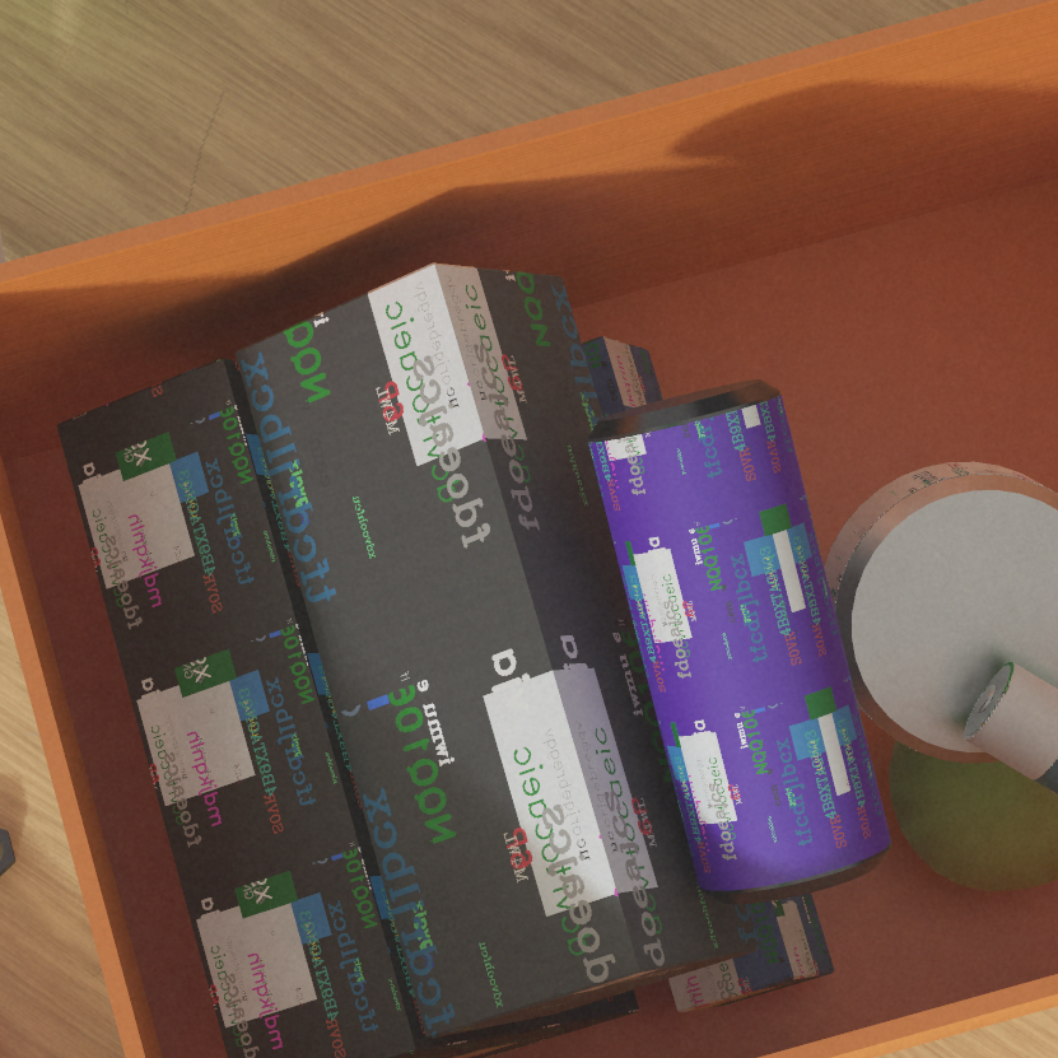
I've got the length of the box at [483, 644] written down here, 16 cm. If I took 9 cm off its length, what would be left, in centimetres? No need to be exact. Going by the figure you gave, it's 7 cm.
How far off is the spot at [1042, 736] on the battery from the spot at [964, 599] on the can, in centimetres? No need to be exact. I get 4 cm.
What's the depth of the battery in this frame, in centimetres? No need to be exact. It's 89 cm away.
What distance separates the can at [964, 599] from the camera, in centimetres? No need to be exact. The depth is 90 cm.
